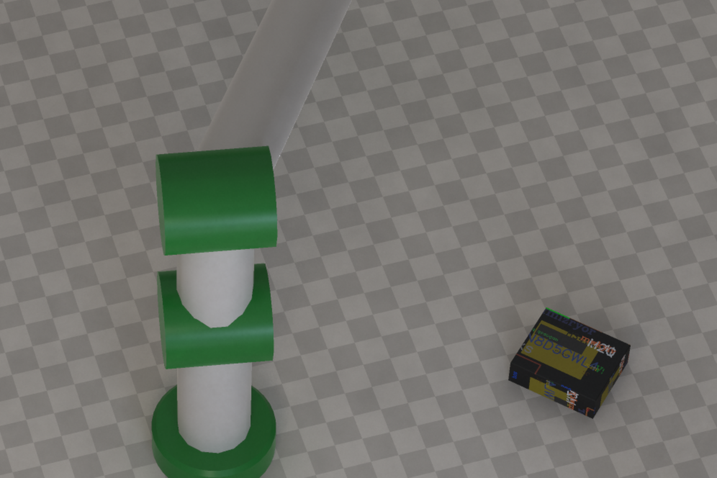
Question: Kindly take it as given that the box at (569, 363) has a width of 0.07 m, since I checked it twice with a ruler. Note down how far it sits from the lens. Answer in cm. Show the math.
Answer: Real size = 7.0 cm (given)
Edges: (524, 341), (614, 383)
Size in pixels = sqrt((614 - 524)^2 + (383 - 341)^2) = 99 px
Focal length ≈ 3560 px
Distance = focal length * real size / size in pixels = 3560 * 7.0 / 99 = 251.7 cm
